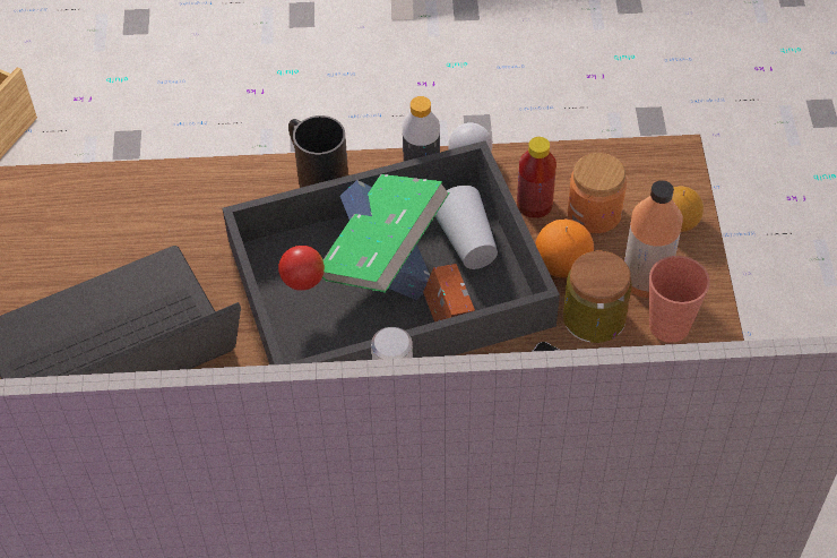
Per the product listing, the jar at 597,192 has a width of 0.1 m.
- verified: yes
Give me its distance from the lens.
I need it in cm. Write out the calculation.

Real size = 10.0 cm (from the question)
Opposite edges: (570, 190), (623, 195)
Size in pixels = √((623 − 570)² + (195 − 190)²) = 53 px
Focal length ≈ 1490 px
Depth = focal length × real size ÷ size in pixels = 1490 × 10.0 ÷ 53 = 281.1 cm
